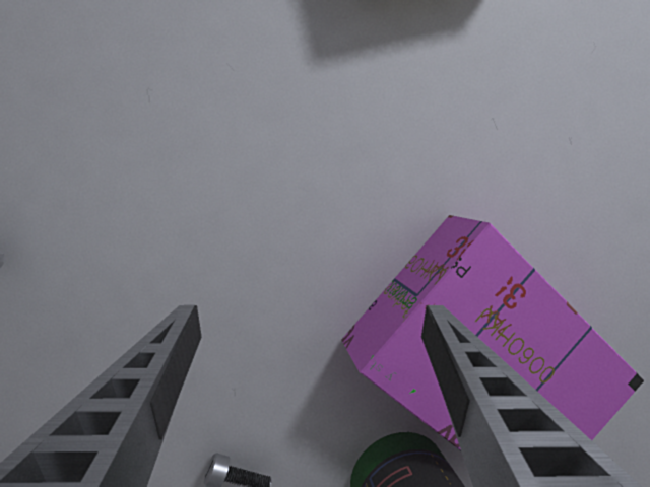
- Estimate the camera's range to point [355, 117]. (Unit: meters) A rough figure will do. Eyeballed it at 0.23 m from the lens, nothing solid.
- 0.19 m.
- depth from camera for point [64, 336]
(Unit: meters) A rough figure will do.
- 0.18 m.
